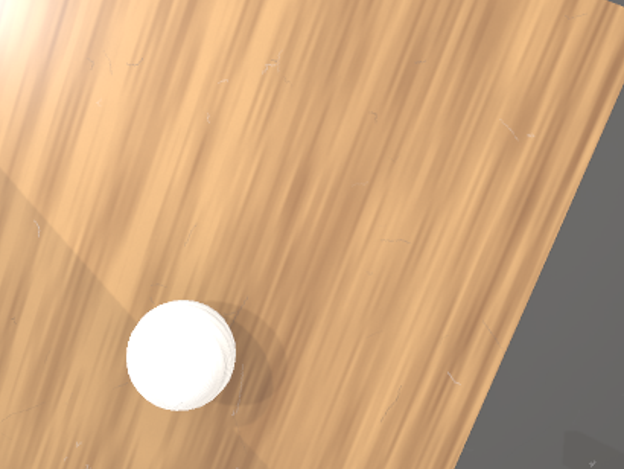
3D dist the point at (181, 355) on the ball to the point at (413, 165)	11 cm
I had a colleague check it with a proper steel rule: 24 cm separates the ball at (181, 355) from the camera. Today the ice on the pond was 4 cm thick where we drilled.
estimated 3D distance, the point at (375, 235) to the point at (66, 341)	13 cm
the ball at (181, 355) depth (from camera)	24 cm
